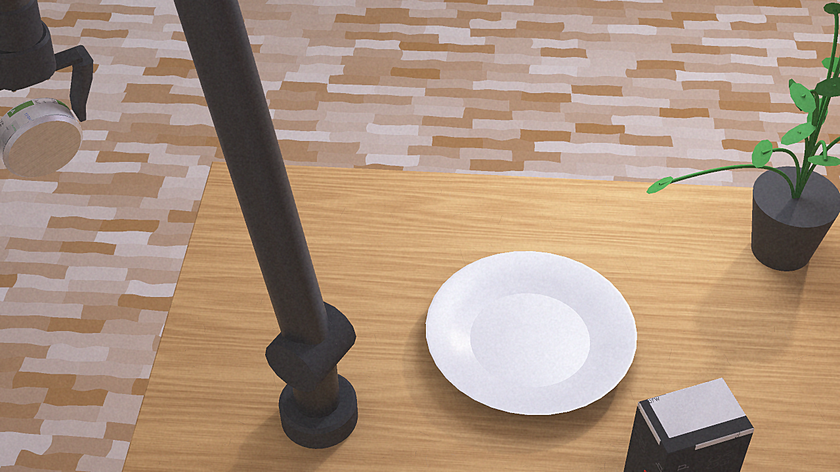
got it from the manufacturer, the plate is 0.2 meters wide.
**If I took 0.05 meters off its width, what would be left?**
0.15 meters.

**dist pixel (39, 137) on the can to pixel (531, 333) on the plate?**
0.49 meters.

